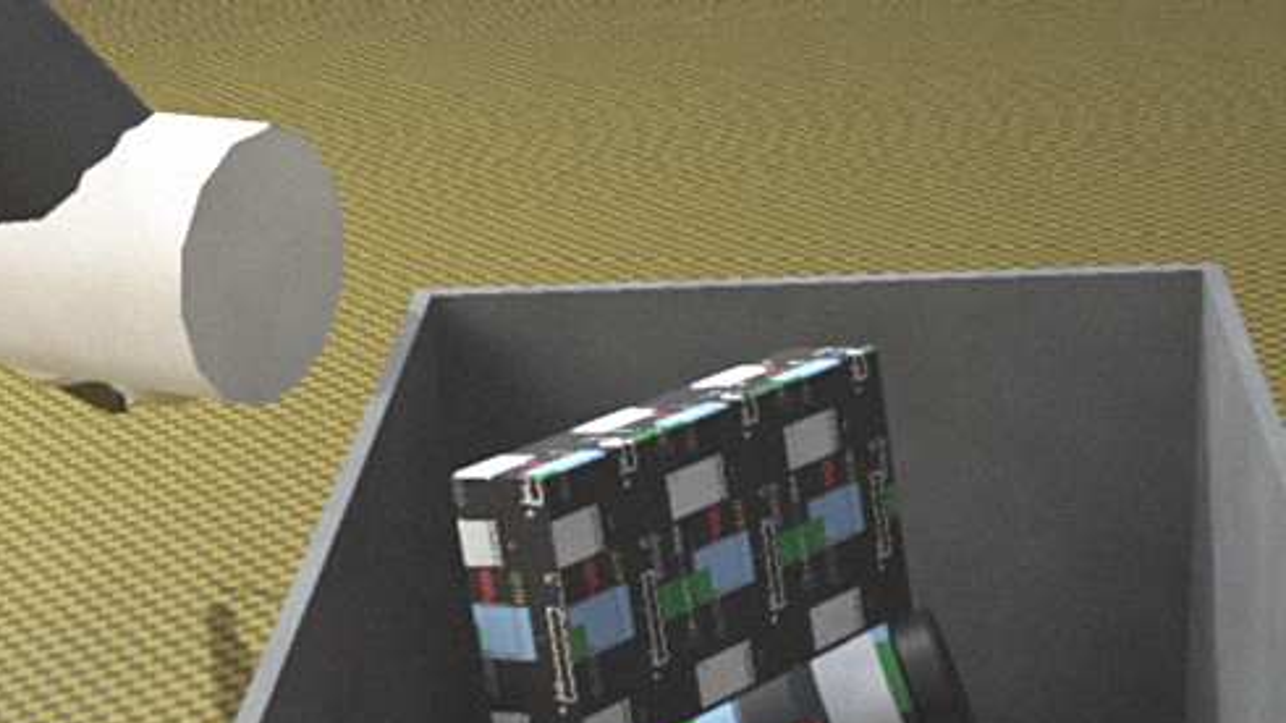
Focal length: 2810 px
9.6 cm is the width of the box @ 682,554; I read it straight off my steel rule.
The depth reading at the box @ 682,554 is 85.2 cm.
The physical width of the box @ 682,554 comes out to 9.6 cm.
